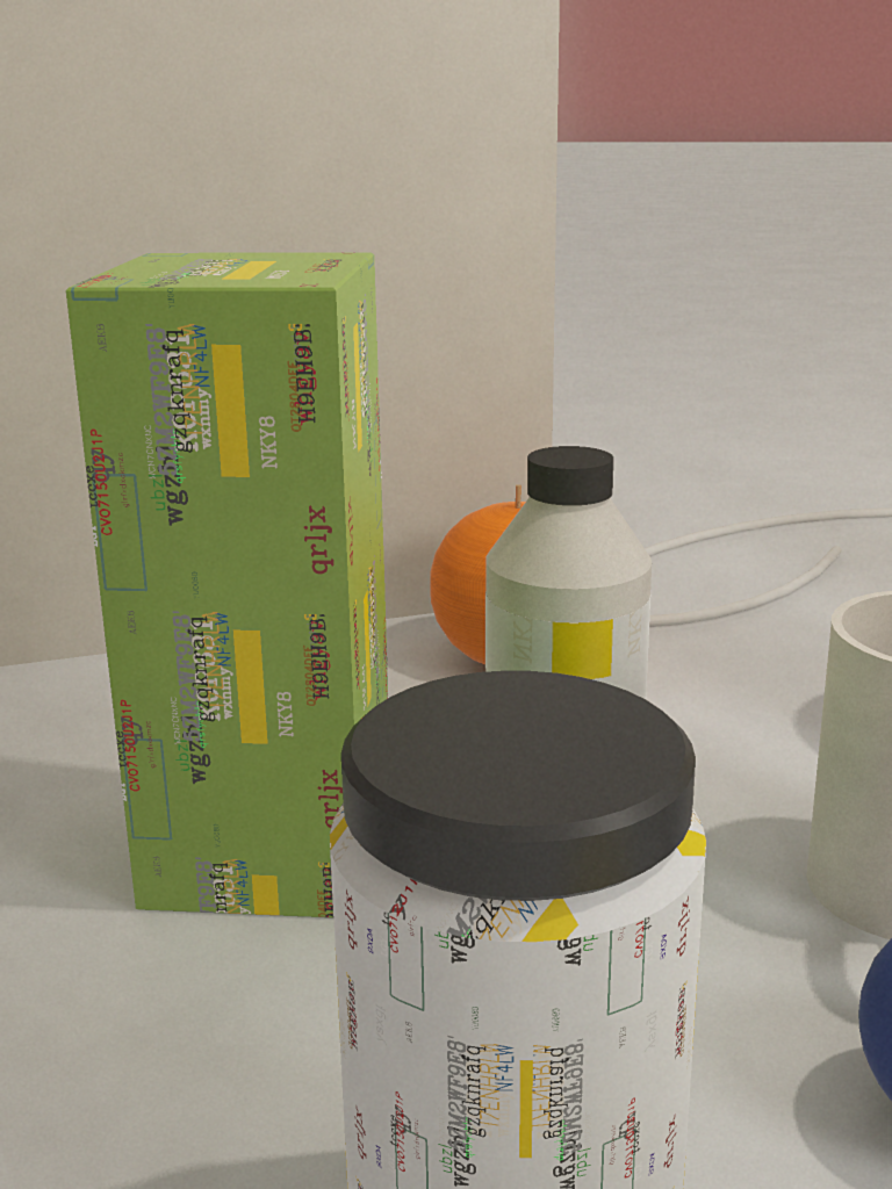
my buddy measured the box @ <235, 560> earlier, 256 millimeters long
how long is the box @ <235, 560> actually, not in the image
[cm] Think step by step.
Real size = 25.6 cm (your figure)
No estimate is needed, so the answer is 25.6 cm.
